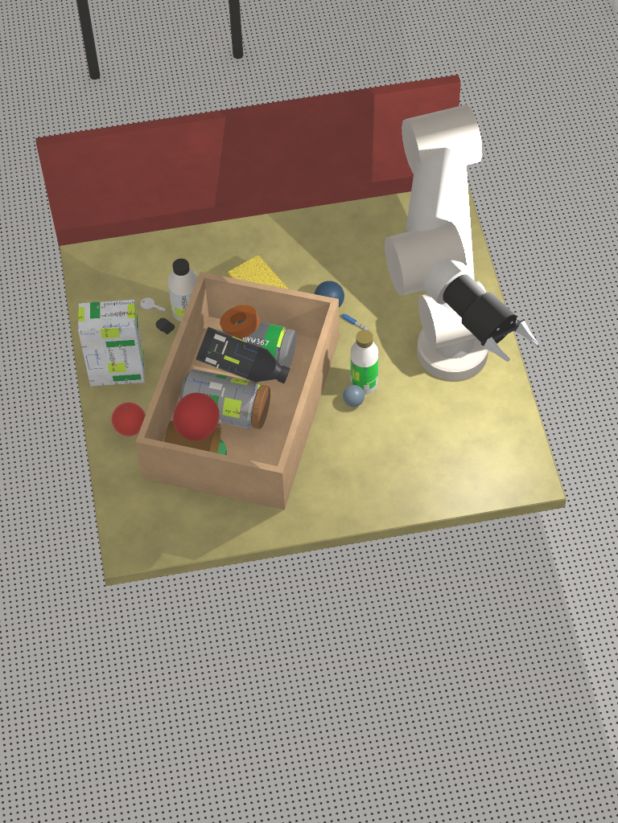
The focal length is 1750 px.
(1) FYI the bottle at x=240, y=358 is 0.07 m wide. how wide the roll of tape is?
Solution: 0.08 m.
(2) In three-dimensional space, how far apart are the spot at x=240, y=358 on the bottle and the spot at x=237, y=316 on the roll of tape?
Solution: 0.15 m.
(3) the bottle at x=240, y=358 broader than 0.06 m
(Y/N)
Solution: Y.
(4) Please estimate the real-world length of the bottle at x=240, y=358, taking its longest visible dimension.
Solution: 0.18 m.
